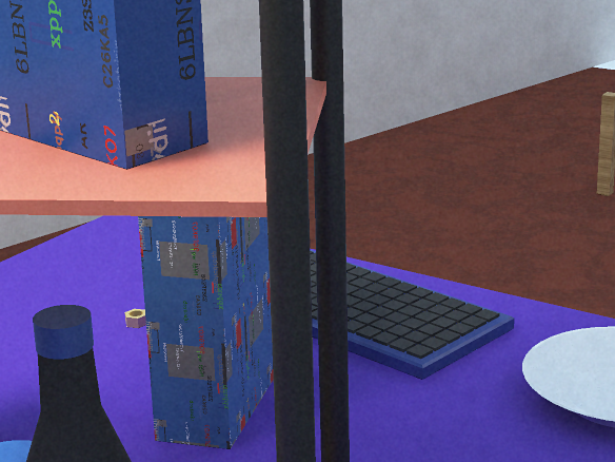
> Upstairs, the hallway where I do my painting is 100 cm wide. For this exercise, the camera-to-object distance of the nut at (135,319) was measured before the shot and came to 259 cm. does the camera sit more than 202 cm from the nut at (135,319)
Yes
